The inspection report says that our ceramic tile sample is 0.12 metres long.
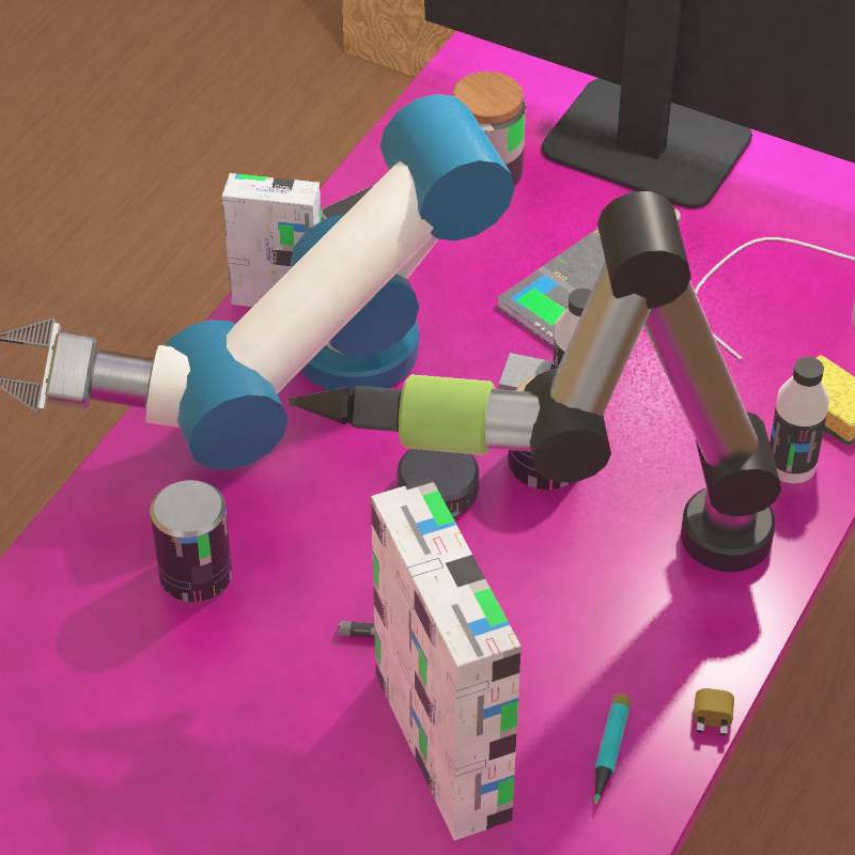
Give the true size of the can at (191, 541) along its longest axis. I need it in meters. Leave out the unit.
0.12
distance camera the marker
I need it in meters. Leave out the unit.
2.11
